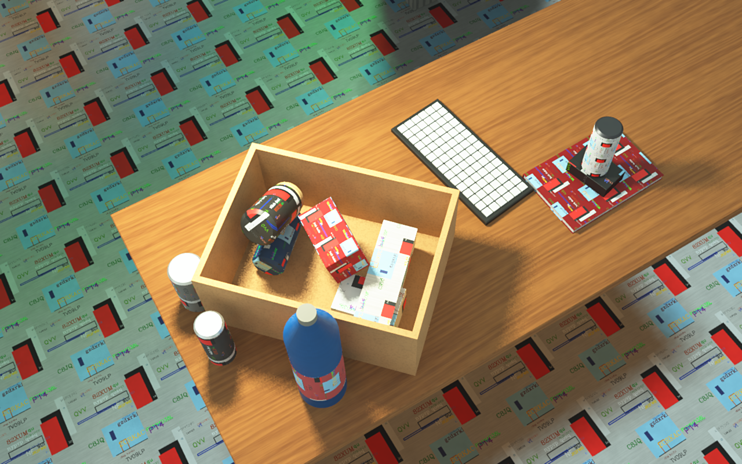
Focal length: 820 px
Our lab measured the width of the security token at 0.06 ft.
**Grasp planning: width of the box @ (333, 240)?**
0.2 ft

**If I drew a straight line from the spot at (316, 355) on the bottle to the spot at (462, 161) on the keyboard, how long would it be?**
2 ft

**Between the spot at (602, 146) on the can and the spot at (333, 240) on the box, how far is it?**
1.8 ft

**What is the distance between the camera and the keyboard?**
5.6 ft

